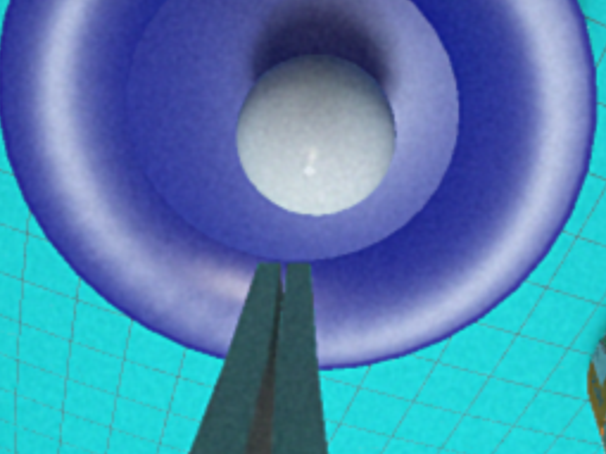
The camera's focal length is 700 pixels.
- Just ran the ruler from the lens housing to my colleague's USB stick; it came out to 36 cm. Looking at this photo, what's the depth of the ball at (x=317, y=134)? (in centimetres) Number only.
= 15.2
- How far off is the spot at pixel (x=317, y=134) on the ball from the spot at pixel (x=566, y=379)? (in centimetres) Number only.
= 14.9
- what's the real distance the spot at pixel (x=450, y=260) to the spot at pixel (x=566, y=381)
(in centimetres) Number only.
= 8
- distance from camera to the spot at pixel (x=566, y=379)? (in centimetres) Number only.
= 24
